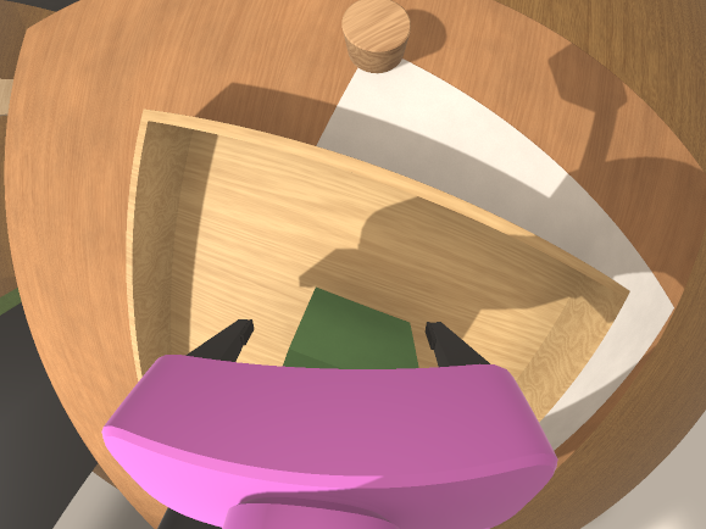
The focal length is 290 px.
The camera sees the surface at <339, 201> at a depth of 15 cm.
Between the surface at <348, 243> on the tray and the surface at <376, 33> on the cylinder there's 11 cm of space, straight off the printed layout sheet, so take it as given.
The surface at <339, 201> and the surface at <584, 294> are 17 cm apart.
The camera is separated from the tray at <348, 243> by 16 cm.
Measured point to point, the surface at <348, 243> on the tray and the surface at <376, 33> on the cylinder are 11 cm apart.
